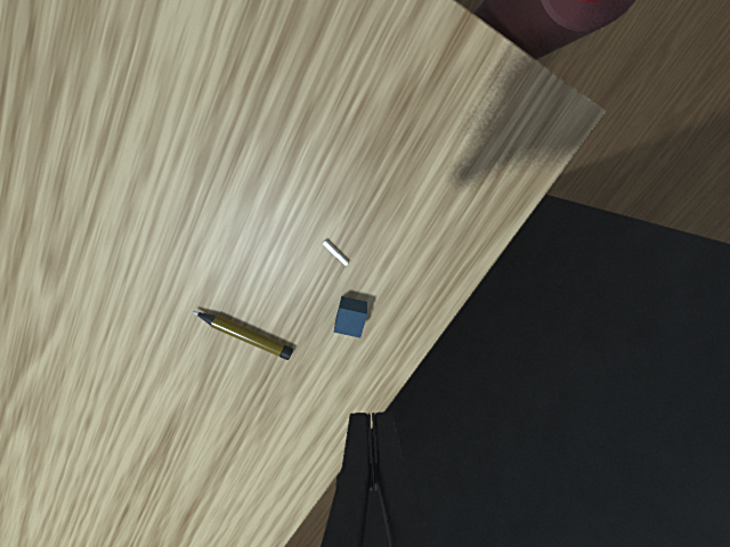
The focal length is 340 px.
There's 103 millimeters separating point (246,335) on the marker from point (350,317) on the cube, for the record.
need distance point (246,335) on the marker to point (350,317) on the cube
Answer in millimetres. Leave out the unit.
103
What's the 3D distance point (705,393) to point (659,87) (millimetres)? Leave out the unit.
860
